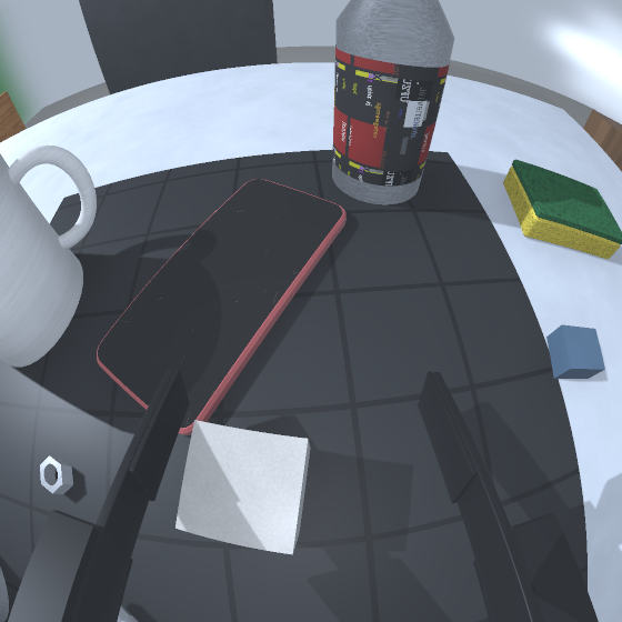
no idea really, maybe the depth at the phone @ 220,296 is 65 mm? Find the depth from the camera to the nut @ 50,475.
102 mm
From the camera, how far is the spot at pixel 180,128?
250 mm
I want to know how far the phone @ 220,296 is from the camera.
144 mm
